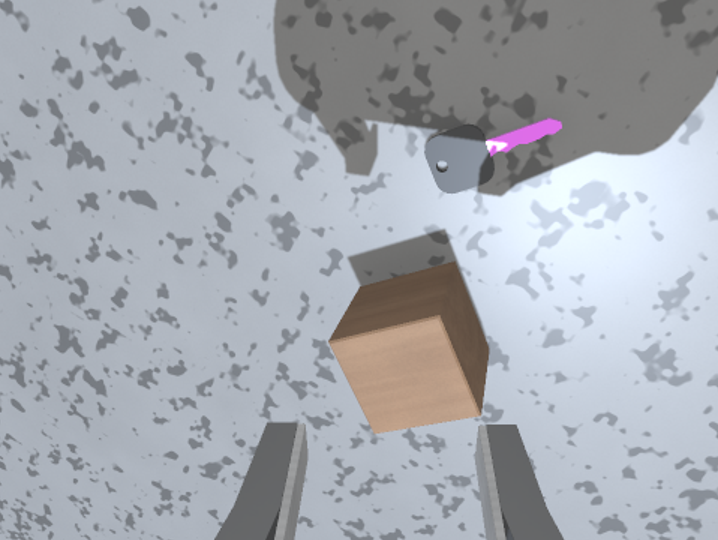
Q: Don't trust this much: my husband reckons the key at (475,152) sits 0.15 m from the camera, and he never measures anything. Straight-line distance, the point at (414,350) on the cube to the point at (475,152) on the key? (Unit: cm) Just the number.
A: 6.7
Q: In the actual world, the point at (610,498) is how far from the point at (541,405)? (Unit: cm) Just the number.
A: 5.4
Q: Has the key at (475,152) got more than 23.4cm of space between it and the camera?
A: nope
